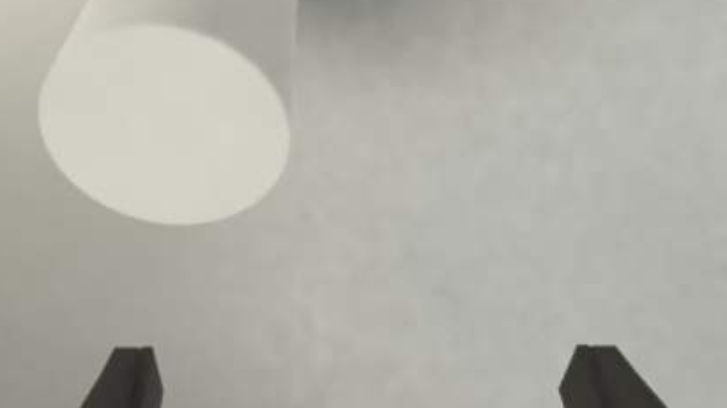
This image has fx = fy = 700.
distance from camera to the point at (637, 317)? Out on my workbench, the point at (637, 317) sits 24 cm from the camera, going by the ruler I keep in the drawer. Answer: 24 cm
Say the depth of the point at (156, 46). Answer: about 7.5 cm
